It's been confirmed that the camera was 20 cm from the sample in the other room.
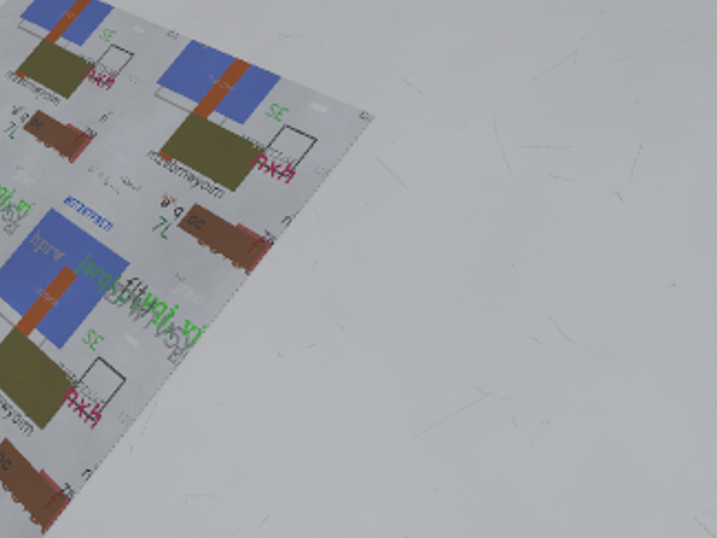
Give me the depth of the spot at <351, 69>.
27.5 cm
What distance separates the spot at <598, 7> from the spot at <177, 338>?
16.5 cm
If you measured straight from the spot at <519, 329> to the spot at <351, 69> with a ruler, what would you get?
11.3 cm
